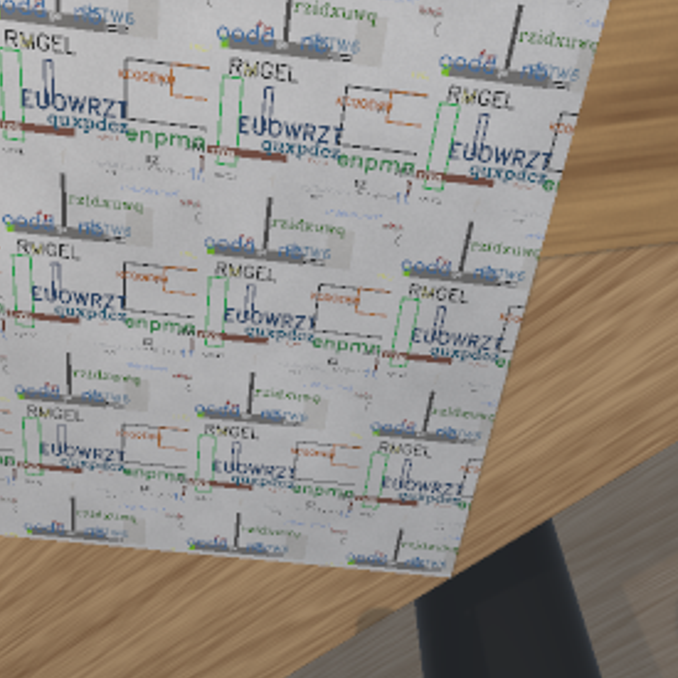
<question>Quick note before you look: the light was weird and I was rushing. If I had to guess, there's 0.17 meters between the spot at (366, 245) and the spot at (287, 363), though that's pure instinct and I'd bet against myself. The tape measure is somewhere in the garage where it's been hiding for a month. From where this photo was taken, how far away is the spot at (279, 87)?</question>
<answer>0.238 meters</answer>
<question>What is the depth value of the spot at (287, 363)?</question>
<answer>0.276 meters</answer>
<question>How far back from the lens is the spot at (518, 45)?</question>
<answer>0.234 meters</answer>
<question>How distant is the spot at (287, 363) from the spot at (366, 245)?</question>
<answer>0.043 meters</answer>
